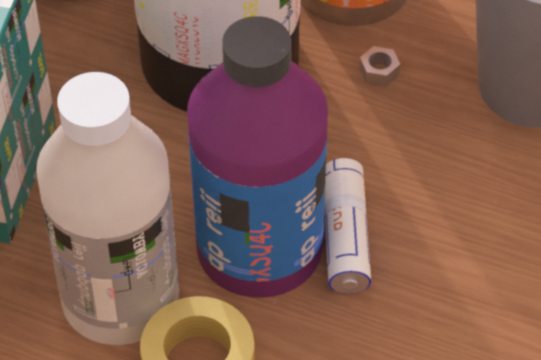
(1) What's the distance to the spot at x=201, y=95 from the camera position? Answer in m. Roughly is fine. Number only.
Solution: 0.74
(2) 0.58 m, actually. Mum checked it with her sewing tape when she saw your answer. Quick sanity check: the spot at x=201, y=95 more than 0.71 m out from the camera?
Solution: No
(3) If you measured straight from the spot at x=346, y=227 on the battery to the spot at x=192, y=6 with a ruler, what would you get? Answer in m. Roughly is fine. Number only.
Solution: 0.1
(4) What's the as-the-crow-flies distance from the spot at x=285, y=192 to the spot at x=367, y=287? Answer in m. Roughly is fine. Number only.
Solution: 0.07
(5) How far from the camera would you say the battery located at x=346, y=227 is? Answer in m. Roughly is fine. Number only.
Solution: 0.64
